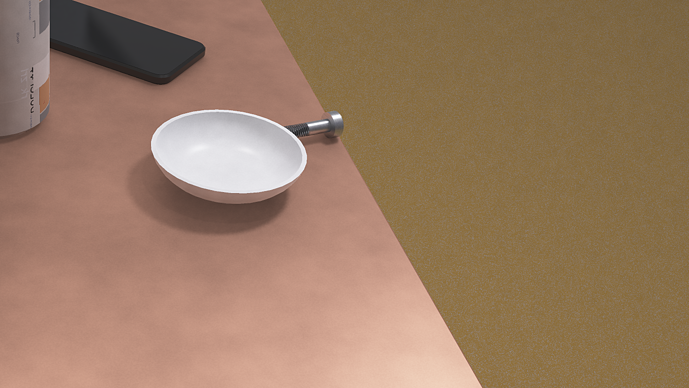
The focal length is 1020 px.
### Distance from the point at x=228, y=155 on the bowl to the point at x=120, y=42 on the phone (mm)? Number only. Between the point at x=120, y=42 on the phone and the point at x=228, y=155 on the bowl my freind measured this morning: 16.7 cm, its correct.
167

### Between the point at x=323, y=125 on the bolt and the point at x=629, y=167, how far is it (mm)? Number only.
1837

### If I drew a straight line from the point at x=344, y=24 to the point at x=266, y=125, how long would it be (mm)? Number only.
2188

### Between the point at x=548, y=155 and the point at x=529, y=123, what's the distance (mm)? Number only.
145

